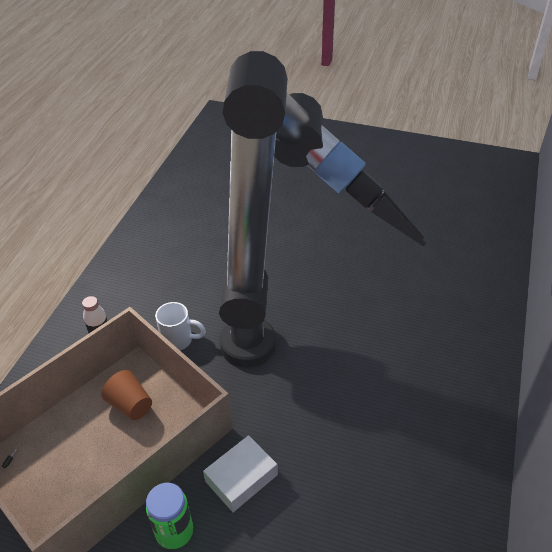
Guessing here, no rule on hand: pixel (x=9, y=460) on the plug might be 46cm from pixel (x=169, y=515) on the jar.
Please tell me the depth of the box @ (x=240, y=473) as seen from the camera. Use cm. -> approximately 117.1cm
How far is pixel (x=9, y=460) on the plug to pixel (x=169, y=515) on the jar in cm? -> approximately 38.2cm
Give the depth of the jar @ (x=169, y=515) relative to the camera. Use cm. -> approximately 103.8cm
